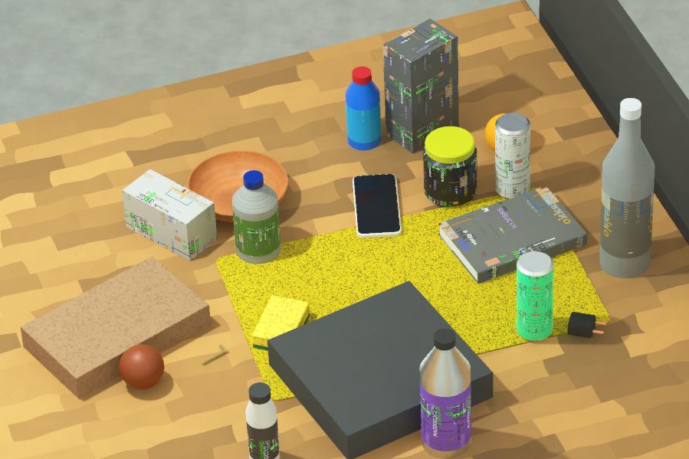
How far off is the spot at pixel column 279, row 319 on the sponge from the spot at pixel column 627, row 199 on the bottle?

That's roughly 0.54 metres.

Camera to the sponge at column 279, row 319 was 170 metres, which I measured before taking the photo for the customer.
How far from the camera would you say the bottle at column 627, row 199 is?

4.18 metres or so.

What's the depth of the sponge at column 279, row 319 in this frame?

170 metres can't be right. It looks like about 4.19 metres.

